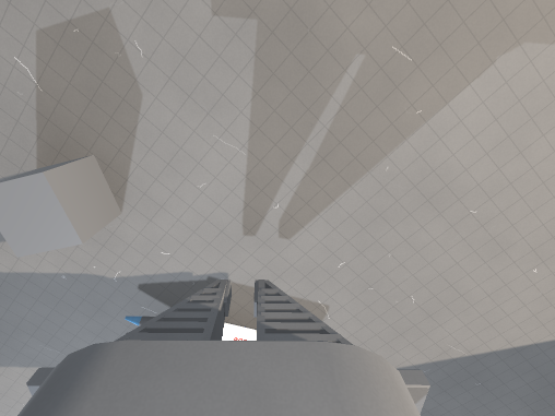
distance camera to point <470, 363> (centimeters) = 18.1
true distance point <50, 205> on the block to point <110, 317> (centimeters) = 9.4
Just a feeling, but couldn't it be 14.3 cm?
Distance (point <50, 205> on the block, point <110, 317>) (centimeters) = 9.4
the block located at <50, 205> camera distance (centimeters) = 10.3
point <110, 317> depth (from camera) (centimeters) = 16.6
